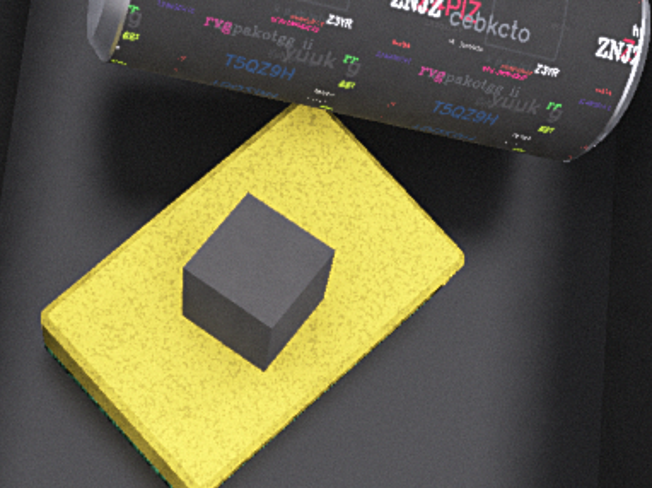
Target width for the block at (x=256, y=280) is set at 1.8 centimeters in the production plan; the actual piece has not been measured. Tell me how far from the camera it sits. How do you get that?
Physical span ≈ 3.2 cm
Opposite edges: (203, 244), (308, 317)
Span in the image = √((308 - 203)² + (317 - 244)²) = 128 px
Focal length ≈ 1290 px
Depth = focal length · physical span / span in the image = 1290 · 3.2 / 128 = 32.2 cm
